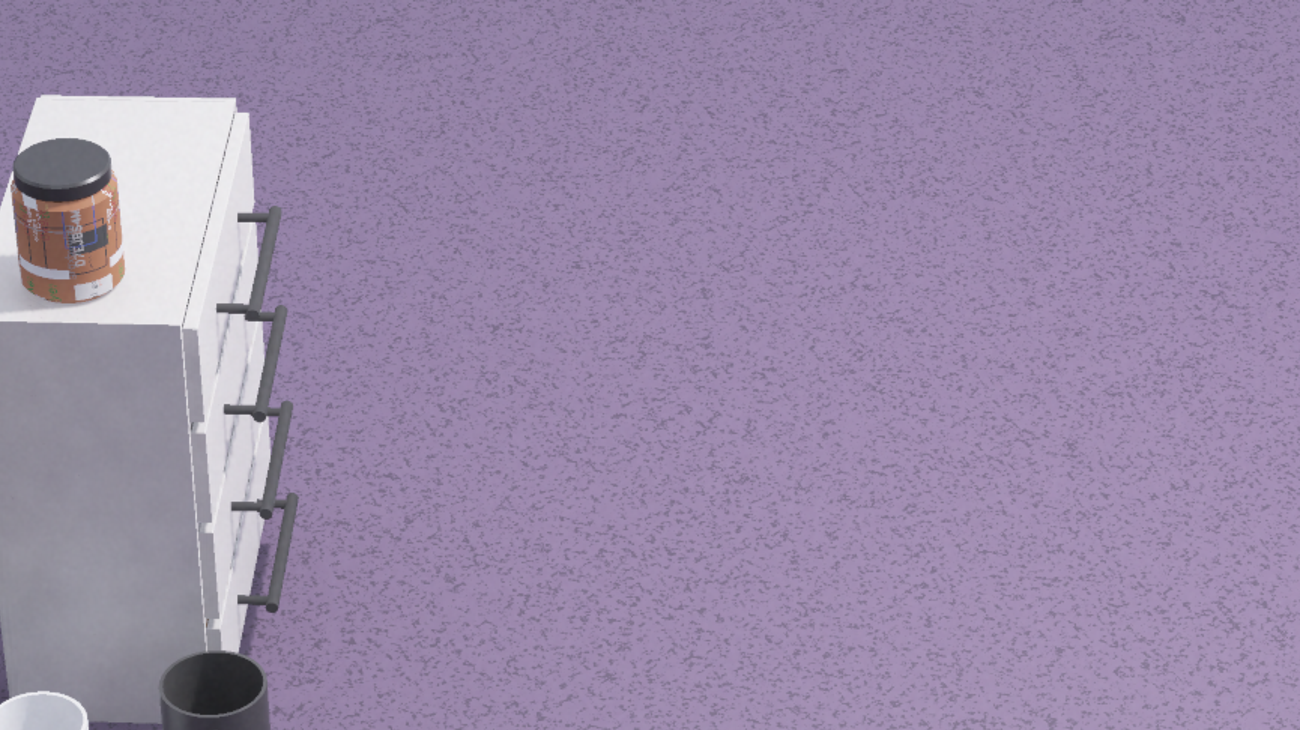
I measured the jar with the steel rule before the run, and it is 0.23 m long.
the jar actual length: 0.23 m
